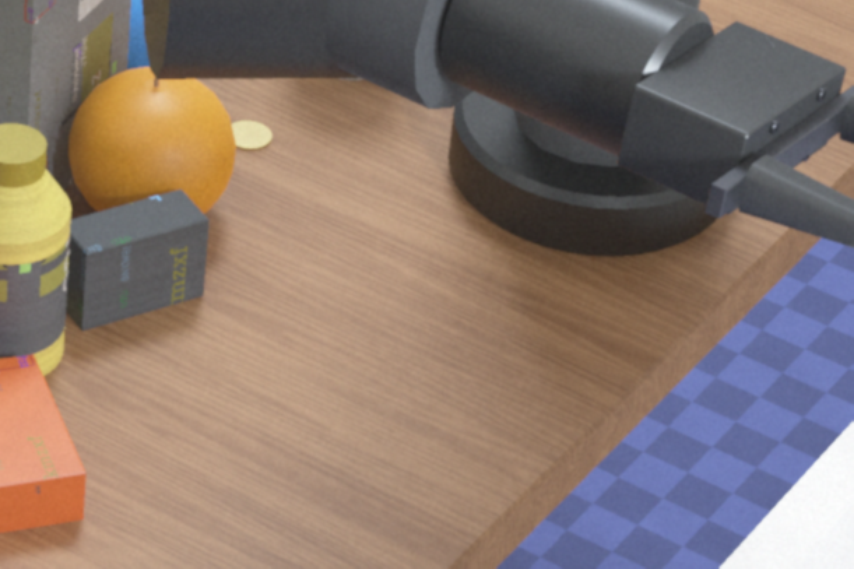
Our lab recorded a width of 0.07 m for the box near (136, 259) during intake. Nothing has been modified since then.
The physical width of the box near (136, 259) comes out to 0.07 m.
